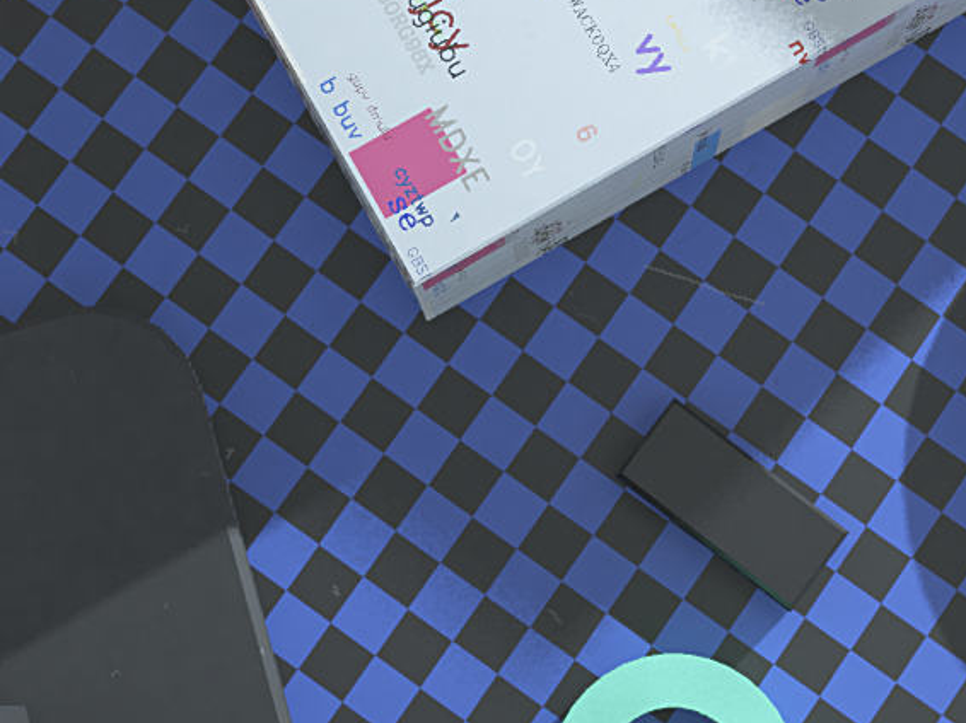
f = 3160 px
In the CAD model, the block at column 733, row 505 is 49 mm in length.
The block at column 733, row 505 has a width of 21 mm.
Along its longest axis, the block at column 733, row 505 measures 49 mm.
